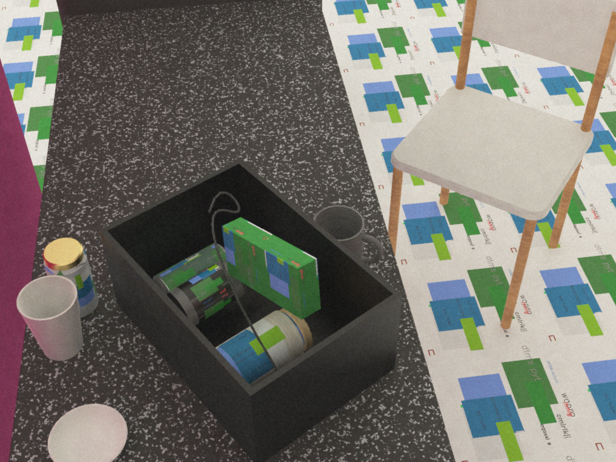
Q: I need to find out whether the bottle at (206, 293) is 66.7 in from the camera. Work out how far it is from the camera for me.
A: 50.3 in from the camera.
